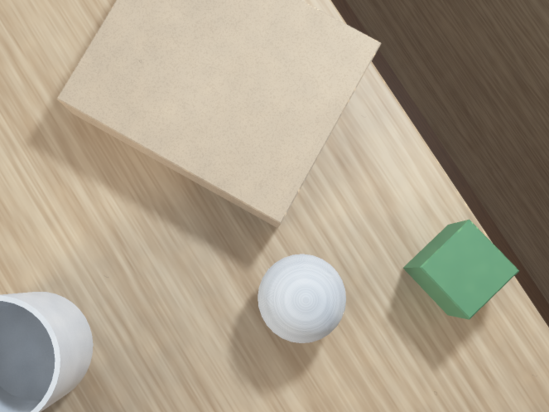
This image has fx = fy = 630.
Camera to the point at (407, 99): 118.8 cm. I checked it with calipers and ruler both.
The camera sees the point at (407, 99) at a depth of 118.8 cm.
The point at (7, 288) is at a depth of 43 cm.
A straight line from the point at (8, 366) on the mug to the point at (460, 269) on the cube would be 30.4 cm long.
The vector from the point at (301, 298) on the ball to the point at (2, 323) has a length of 20.7 cm.
